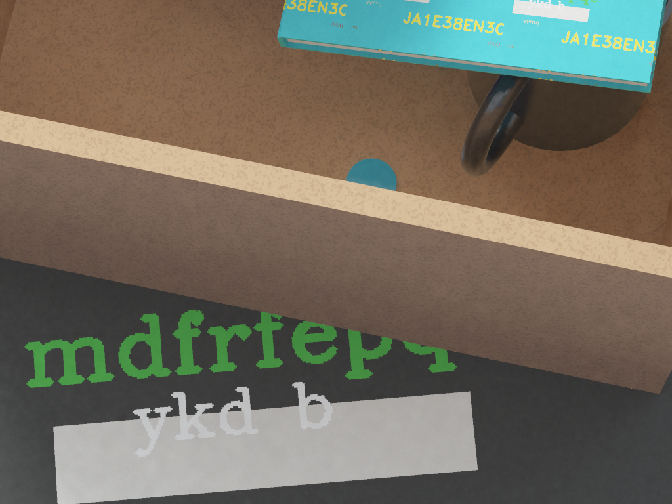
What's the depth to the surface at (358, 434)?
103 centimetres
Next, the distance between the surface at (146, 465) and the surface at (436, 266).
17.3 centimetres
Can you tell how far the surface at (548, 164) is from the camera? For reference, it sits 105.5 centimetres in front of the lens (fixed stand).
105.5 centimetres
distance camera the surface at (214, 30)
107.2 centimetres
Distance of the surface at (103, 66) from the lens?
106.8 centimetres
